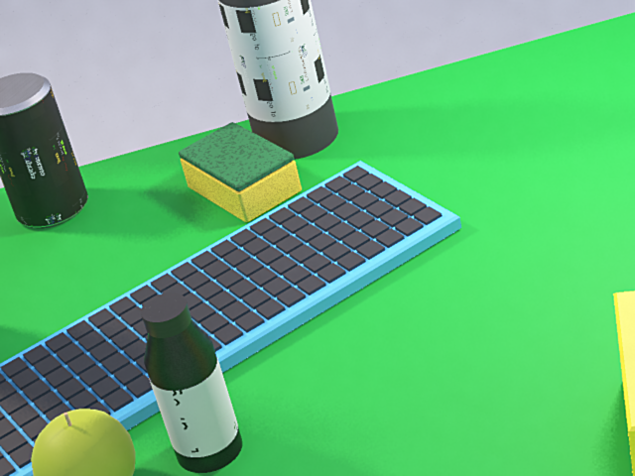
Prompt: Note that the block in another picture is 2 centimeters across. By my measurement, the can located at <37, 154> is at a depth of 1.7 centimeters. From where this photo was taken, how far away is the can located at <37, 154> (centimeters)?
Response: Roughly 124.2 centimeters. The 1.7 centimeters figure must have the wrong number or unit.

